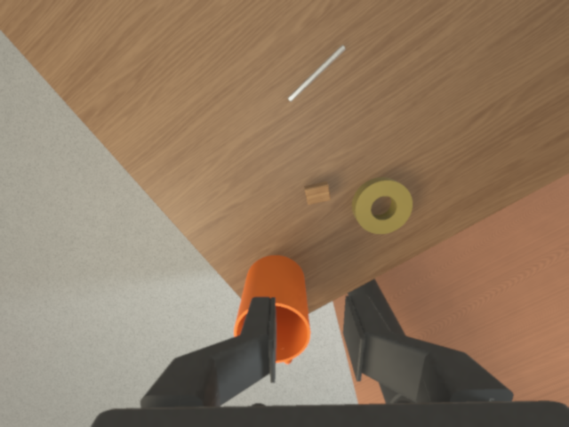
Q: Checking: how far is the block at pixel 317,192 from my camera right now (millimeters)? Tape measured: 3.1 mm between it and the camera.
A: I think there's been a mix-up: it looks like 323 mm, not 3.1 mm.
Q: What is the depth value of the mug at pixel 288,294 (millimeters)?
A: 299 mm
